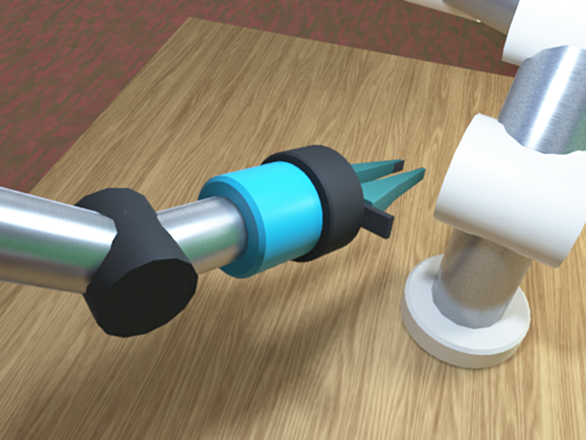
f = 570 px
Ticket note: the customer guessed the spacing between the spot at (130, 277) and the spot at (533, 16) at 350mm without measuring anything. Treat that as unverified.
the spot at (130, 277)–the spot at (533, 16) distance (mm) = 388
